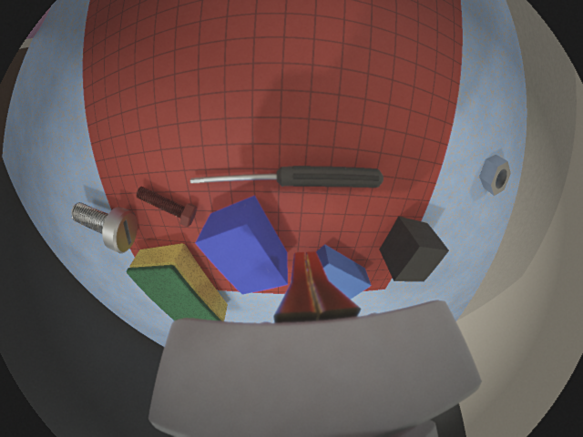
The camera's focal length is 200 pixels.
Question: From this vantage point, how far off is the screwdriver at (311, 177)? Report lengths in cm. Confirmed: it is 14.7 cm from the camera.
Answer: 14.7 cm

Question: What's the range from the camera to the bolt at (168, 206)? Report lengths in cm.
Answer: around 16.2 cm

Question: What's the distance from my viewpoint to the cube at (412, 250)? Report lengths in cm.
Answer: around 15.9 cm

